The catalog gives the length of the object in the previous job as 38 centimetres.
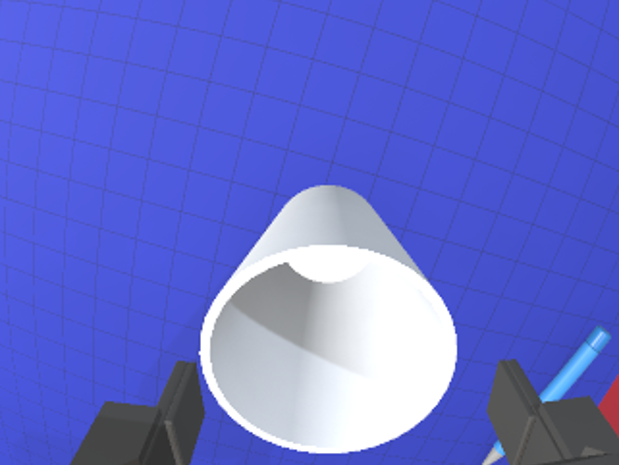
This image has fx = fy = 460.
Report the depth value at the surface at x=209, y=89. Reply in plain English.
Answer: The surface at x=209, y=89 sits 21.4 centimetres from the camera.
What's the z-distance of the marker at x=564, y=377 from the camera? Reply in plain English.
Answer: The camera is separated from the marker at x=564, y=377 by 25.6 centimetres.
